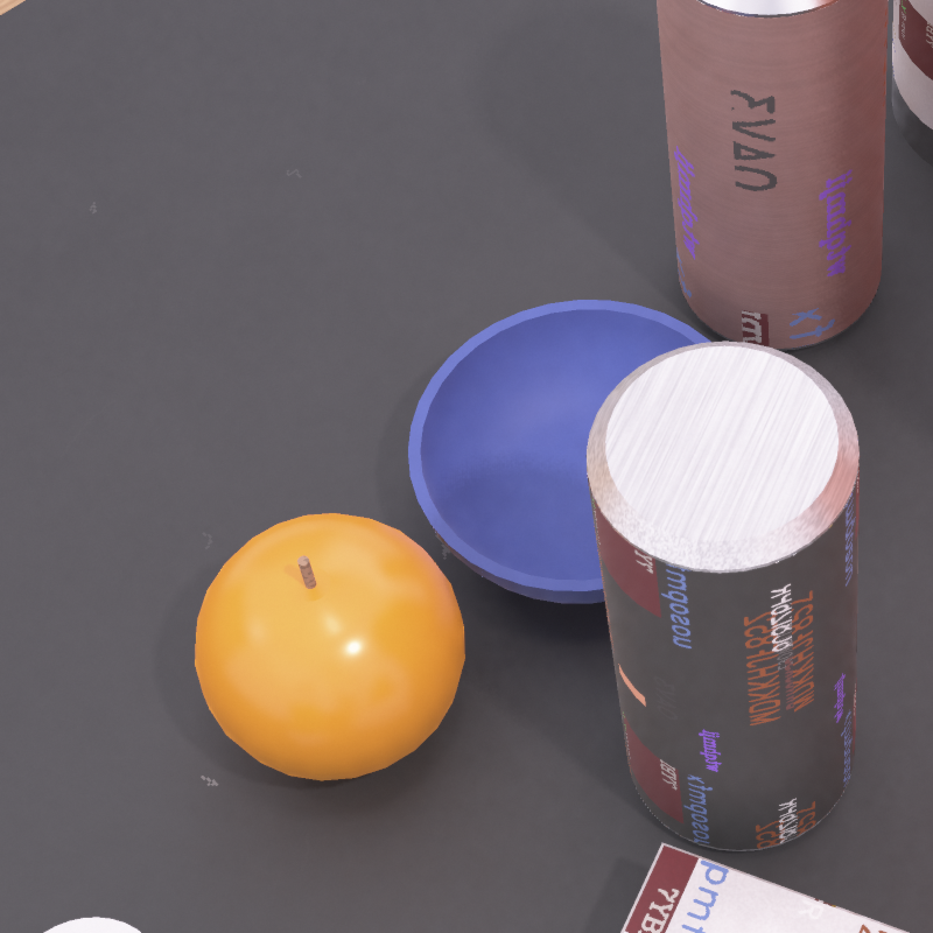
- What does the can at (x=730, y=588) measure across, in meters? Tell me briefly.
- The can at (x=730, y=588) has a width of 0.051 meters.
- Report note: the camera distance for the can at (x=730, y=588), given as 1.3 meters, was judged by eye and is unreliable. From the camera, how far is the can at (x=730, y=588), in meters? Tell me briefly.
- The can at (x=730, y=588) sits 0.514 meters from the camera.
